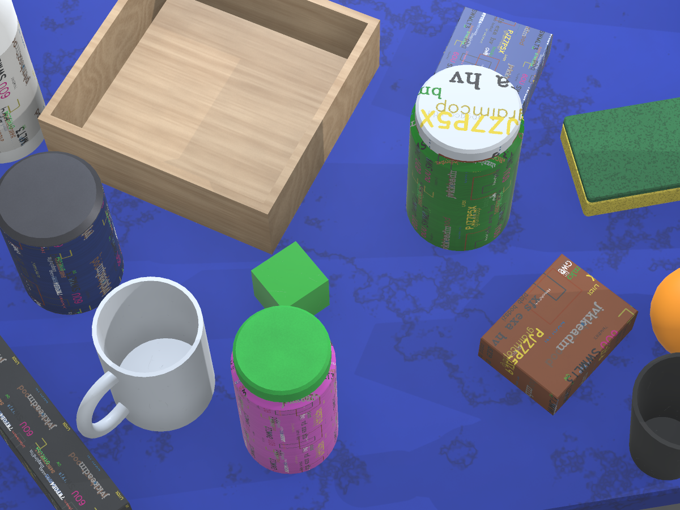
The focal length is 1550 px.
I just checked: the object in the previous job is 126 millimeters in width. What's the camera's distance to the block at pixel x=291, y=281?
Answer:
~1082 millimeters
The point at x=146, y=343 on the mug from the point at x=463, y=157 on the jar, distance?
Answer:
~265 millimeters
